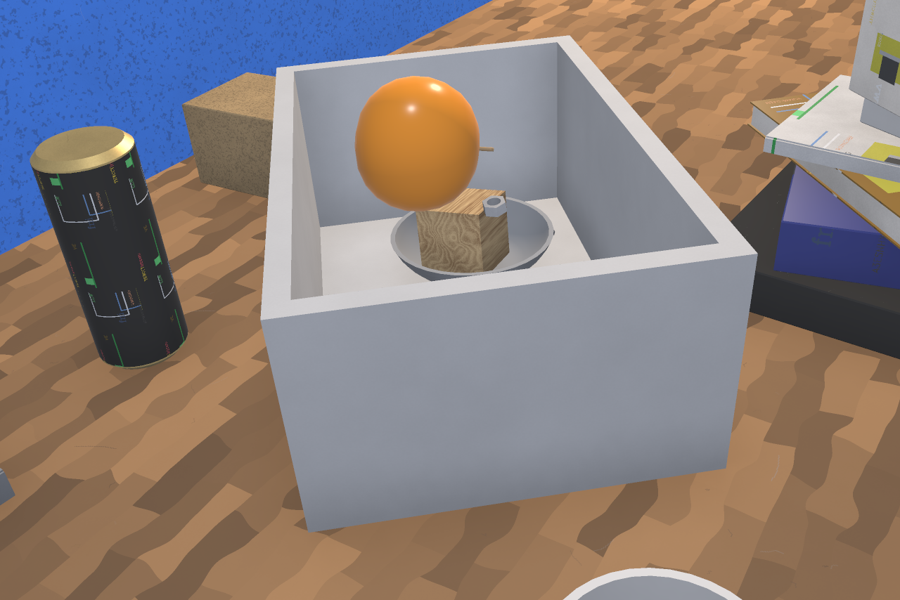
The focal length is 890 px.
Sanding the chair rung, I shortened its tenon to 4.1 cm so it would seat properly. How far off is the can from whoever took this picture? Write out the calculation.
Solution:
True span ~ 13.9 cm
Edge pixels: (74, 129), (153, 365)
Span in the image = sqrt((153 - 74)**2 + (365 - 129)**2) = 249 px
Depth = focal length * true span / span in the image = 890 * 13.9 / 249 = 49.7 cm
